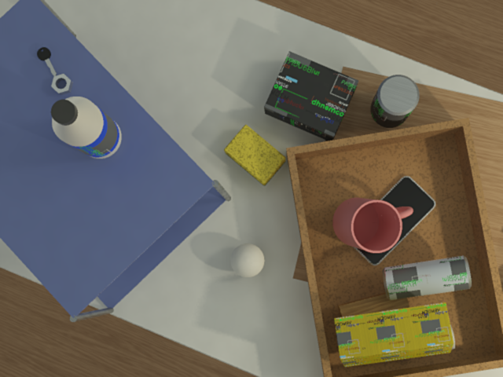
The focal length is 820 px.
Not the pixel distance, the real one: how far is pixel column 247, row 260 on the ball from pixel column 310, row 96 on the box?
0.29 m
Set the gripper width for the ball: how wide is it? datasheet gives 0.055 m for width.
0.055 m
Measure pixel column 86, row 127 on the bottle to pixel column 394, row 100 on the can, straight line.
0.512 m
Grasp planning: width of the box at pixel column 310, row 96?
0.126 m
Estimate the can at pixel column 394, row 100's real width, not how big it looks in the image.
0.063 m
